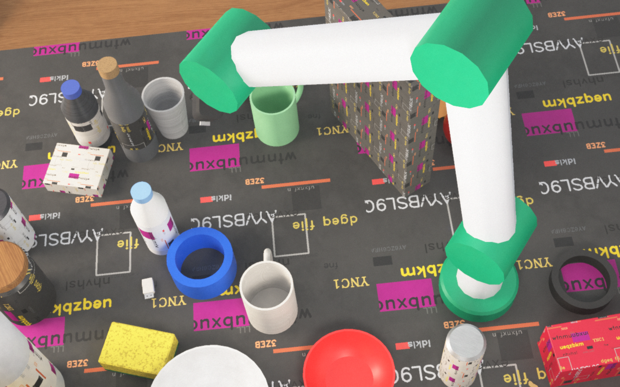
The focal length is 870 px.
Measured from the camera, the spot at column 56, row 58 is 160 cm away.
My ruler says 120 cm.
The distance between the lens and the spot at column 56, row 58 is 120 cm.
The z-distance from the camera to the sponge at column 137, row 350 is 96 cm.
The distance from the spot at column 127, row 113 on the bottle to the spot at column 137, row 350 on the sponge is 27 cm.
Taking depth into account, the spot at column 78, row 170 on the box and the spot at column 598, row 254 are 63 cm apart.
